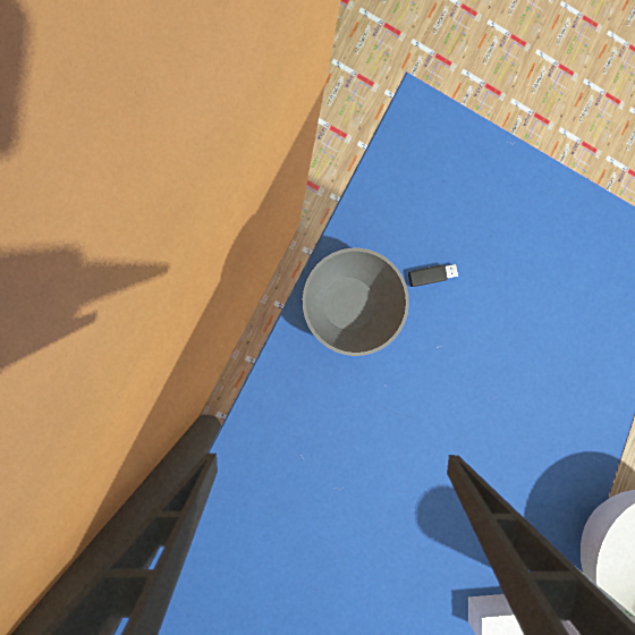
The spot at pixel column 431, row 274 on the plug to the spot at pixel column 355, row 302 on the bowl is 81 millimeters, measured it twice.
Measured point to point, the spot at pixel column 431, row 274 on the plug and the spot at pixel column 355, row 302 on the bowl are 81 millimeters apart.
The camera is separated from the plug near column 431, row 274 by 382 millimeters.
